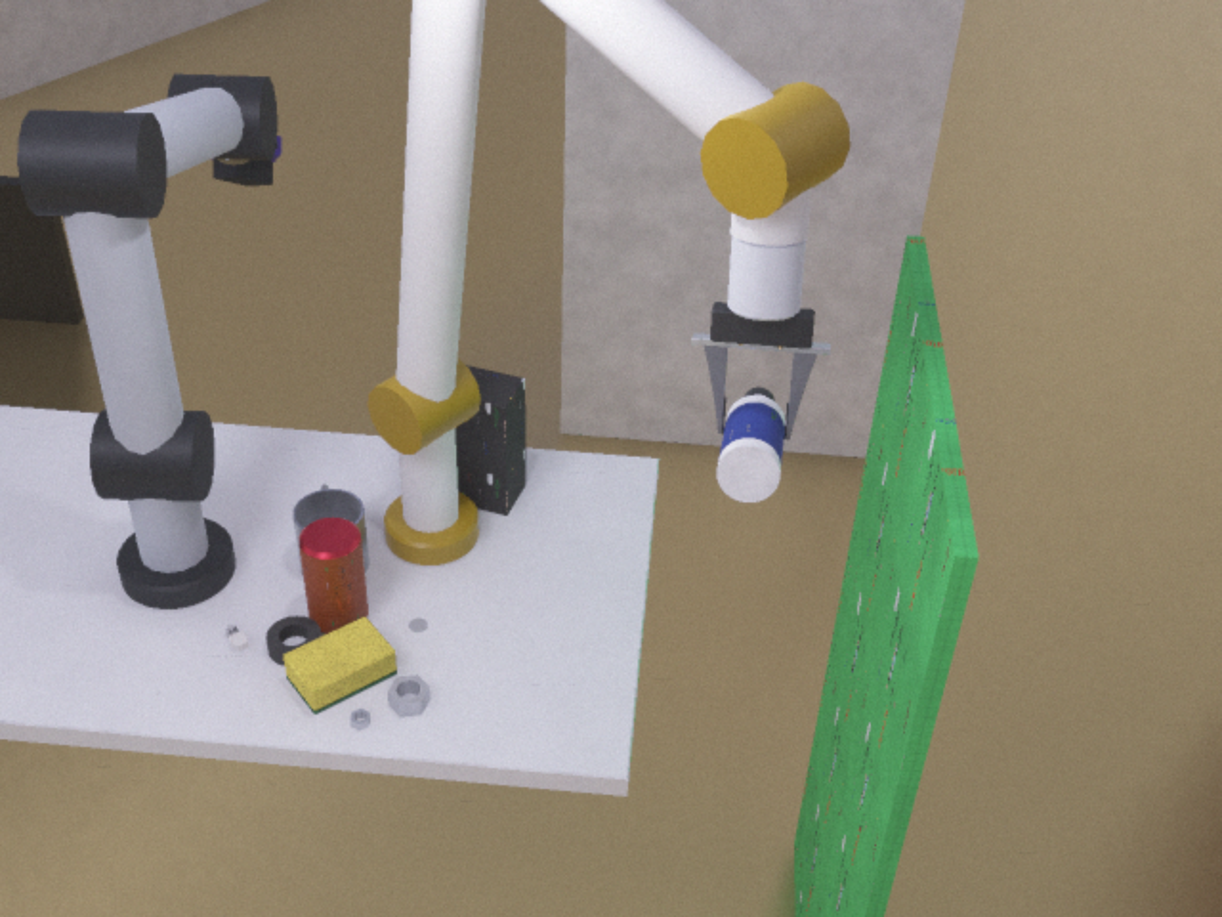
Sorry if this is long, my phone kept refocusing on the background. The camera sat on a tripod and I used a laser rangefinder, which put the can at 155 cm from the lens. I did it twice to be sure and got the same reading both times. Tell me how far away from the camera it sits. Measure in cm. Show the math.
Depth = 155.0 cm, as given
No estimate is needed, so the answer is 155.0 cm.
